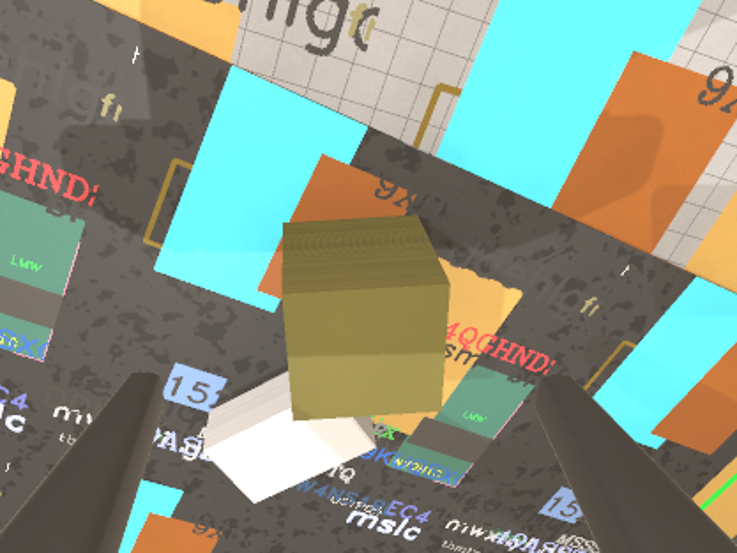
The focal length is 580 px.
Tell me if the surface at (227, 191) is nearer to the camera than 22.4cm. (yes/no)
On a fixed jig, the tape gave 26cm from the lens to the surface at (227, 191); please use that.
no
